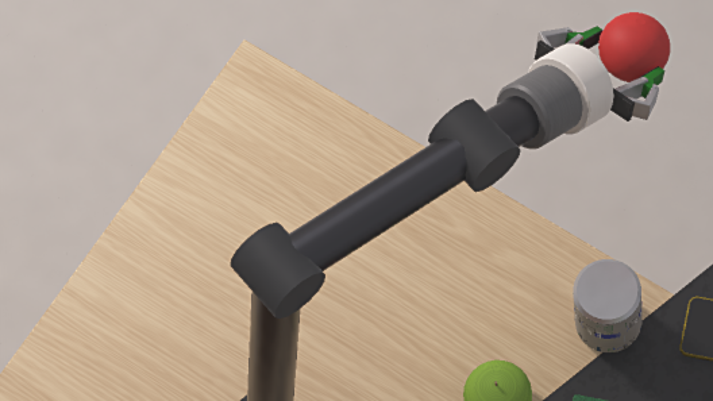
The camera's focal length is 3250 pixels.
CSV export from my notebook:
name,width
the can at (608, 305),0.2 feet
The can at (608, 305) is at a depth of 9.8 feet.
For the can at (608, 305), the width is 0.2 feet.
